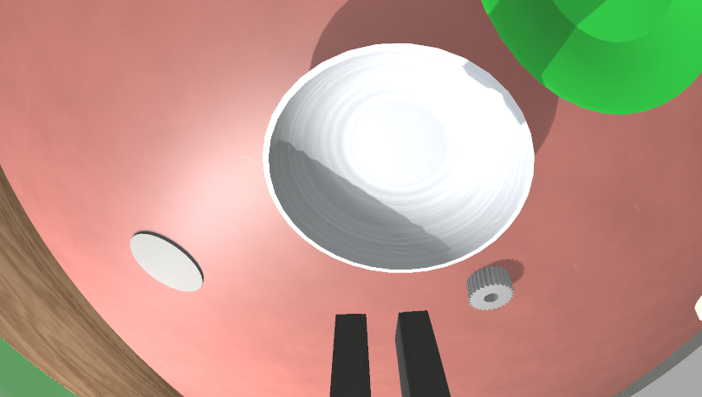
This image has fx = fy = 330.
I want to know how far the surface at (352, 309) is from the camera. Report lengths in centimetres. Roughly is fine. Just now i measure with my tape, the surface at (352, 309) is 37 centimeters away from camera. 37
